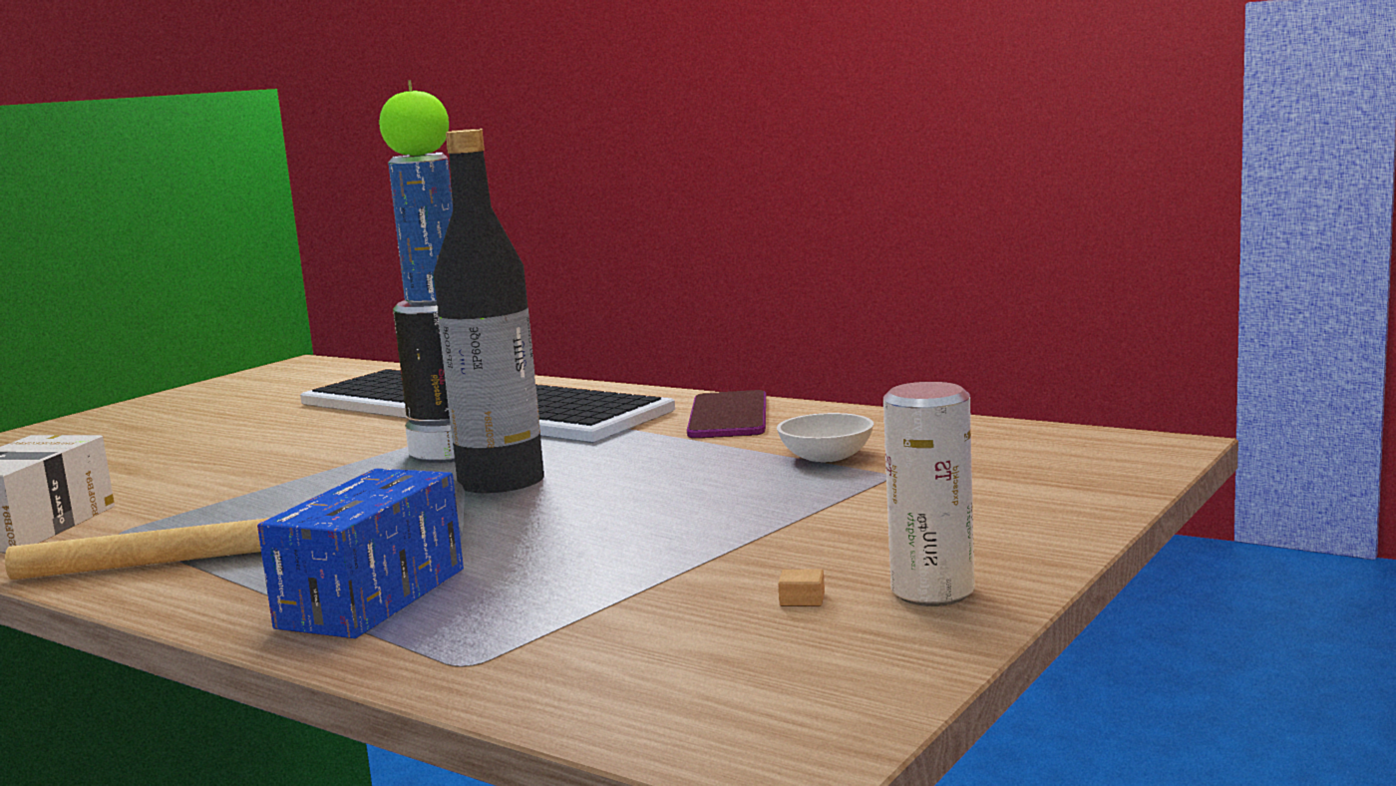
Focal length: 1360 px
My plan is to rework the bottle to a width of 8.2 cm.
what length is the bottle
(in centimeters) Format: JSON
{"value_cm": 30.1}

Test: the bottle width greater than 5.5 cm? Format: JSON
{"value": true}

